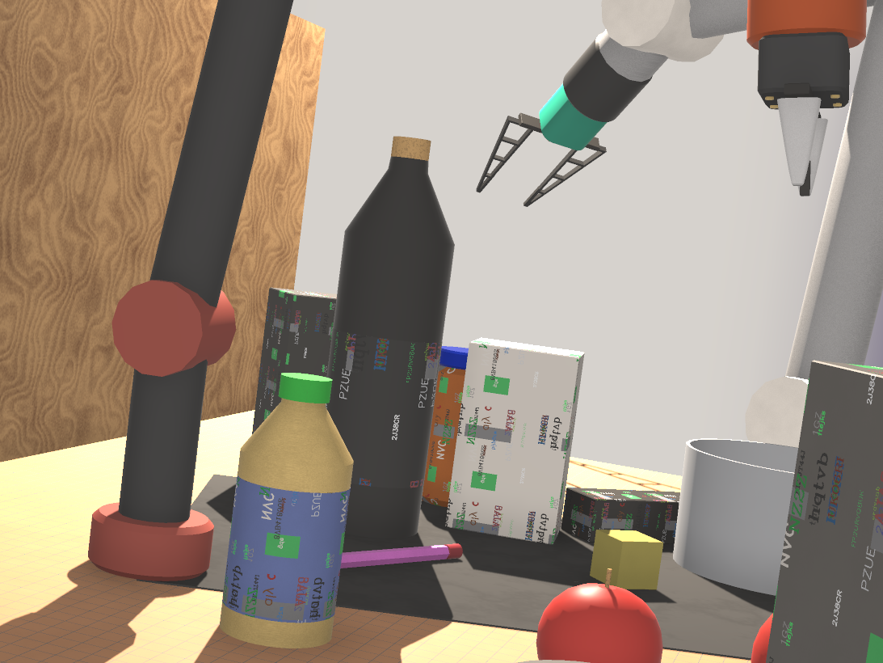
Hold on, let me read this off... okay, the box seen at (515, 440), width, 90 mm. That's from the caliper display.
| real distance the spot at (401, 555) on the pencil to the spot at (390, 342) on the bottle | 163 mm |
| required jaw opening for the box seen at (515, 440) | 90 mm |
